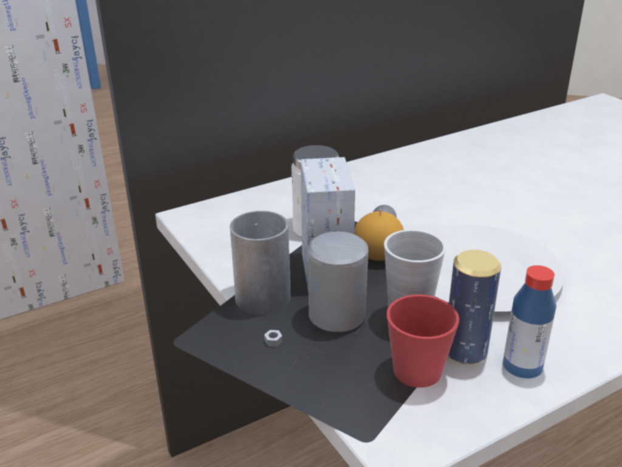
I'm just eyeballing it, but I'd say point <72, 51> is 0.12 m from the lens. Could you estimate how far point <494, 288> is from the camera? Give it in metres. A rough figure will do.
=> 0.78 m
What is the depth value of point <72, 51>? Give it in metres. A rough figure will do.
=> 1.8 m
